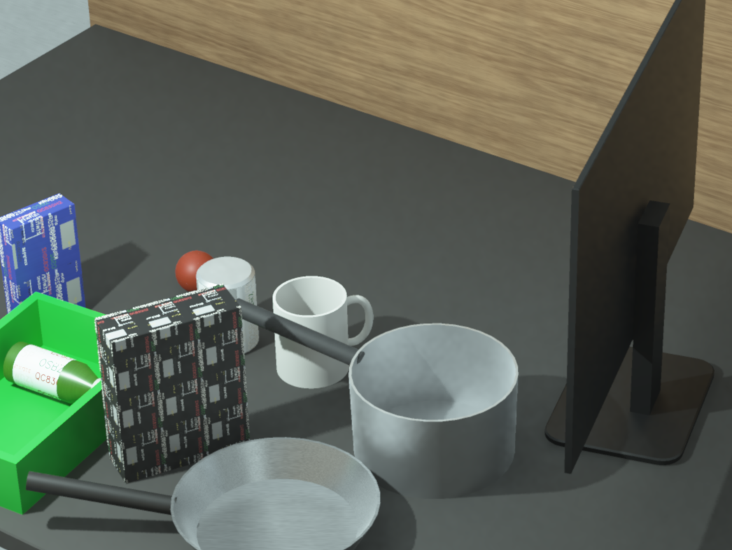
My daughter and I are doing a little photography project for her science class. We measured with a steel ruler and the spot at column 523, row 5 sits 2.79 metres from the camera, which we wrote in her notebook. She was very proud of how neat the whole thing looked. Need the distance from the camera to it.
2.79 metres.
